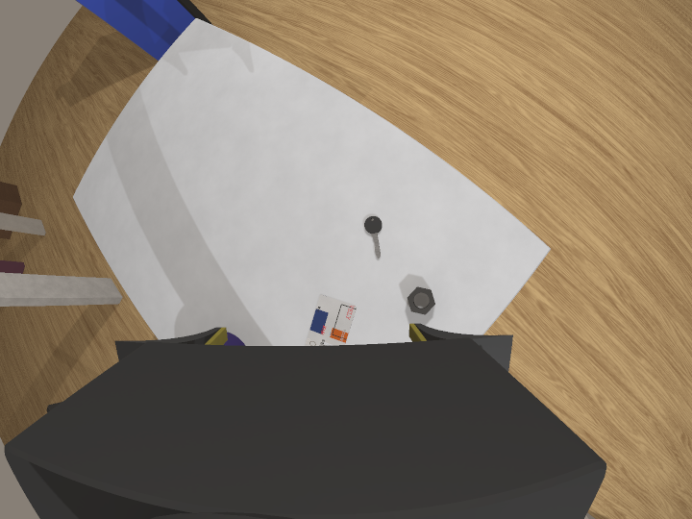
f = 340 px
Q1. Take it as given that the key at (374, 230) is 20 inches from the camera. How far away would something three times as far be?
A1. 60 inches

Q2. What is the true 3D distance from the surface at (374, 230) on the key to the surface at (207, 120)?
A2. 16.4 inches

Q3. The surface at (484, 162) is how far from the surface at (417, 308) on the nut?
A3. 42.9 inches

